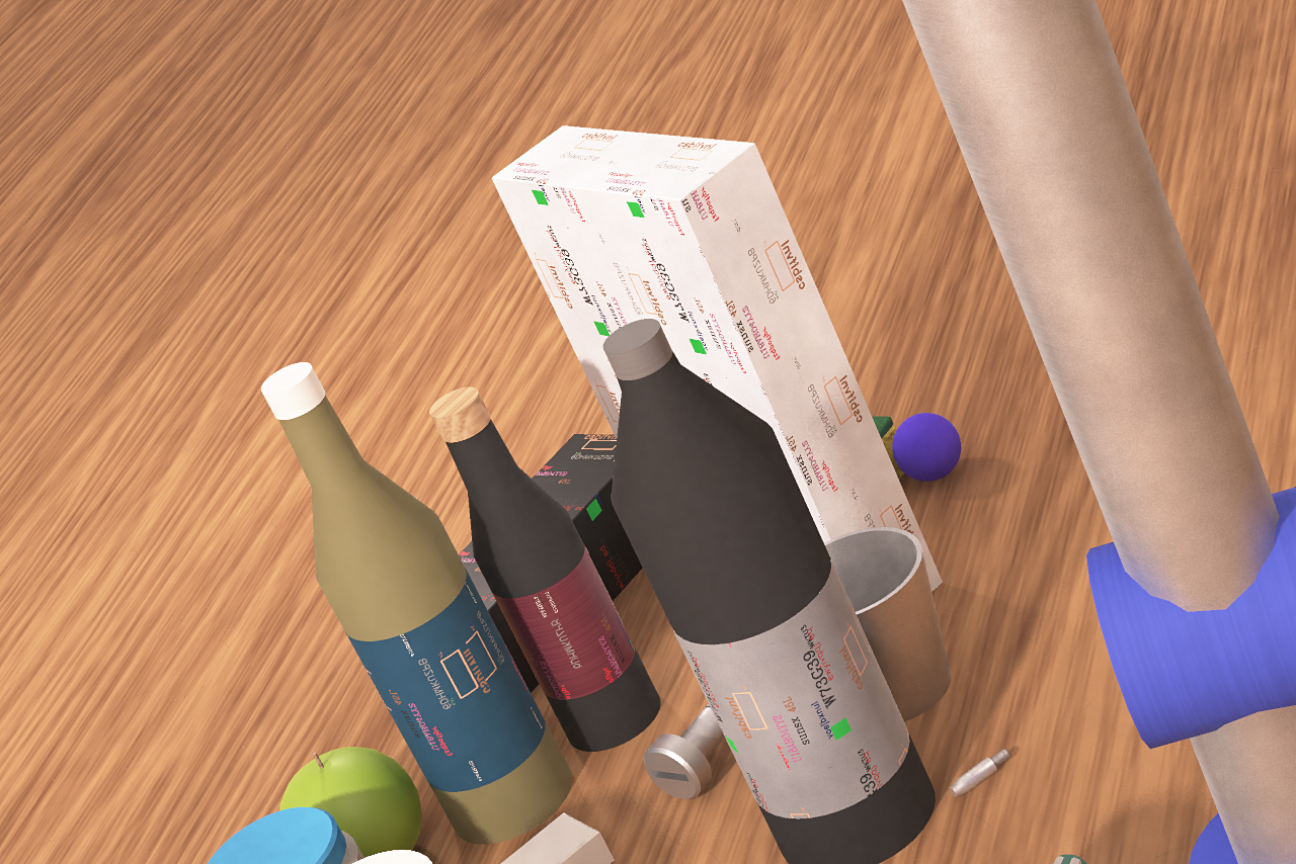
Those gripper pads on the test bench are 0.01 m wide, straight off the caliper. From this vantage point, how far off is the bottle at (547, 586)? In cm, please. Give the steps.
True size ≈ 5.9 cm
Endpoints: (491, 590), (584, 544)
Size in pixels = √((584 - 491)² + (590 - 544)²) = 104 px
Focal length ≈ 2800 px
Distance = focal length × true size / size in pixels = 2800 × 5.9 / 104 = 158.8 cm
